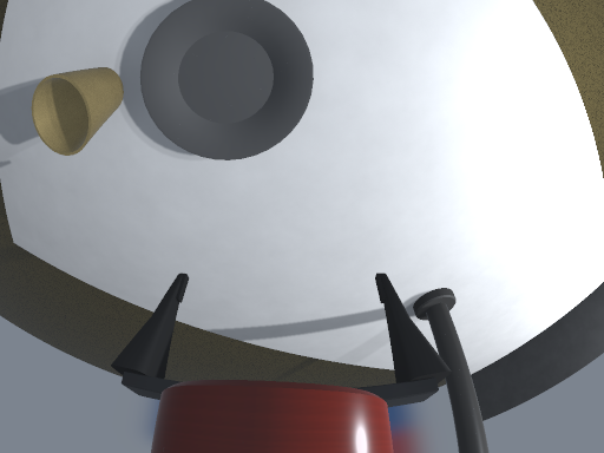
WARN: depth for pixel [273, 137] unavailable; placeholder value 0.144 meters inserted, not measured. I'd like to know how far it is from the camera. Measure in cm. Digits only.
26.8

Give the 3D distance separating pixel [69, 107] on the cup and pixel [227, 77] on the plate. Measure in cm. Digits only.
17.8

